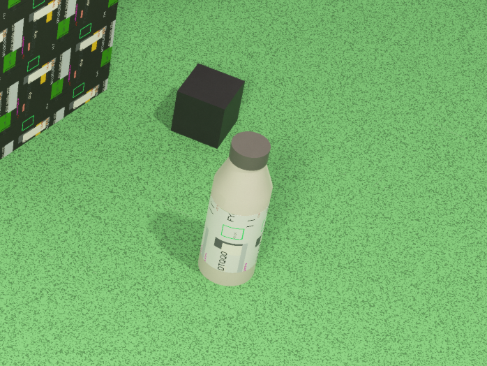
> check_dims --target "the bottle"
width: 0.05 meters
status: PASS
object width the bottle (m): 0.05
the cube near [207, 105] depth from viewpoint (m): 1.76
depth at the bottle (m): 1.59
